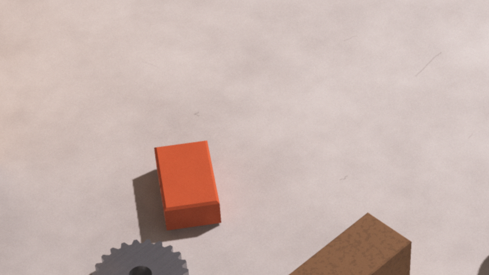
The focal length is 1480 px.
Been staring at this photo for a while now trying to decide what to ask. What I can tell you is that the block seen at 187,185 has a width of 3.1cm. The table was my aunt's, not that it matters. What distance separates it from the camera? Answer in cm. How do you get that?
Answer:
Actual size = 3.1 cm (given)
Endpoints: (160, 189), (214, 180)
Size in pixels = √((214 − 160)² + (189 − 180)²) = 55 px
Distance = focal length × actual size ÷ size in pixels = 1480 × 3.1 ÷ 55 = 83.4 cm
